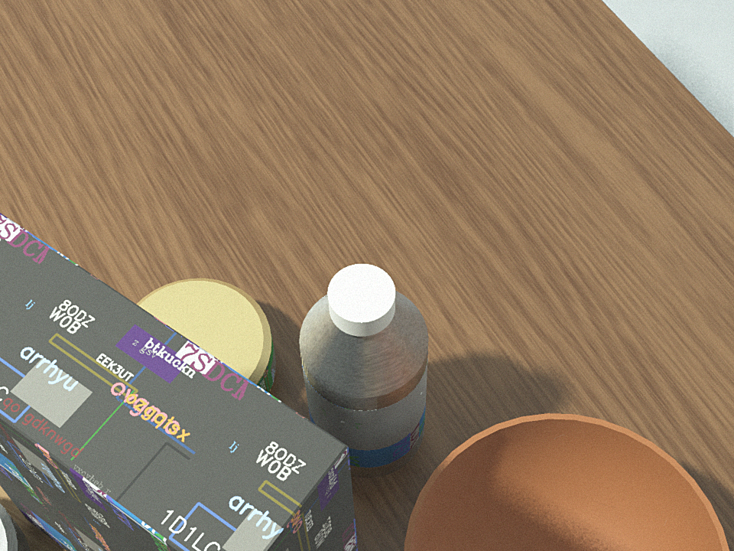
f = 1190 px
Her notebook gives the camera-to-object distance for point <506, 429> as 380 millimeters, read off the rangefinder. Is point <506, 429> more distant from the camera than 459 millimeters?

No

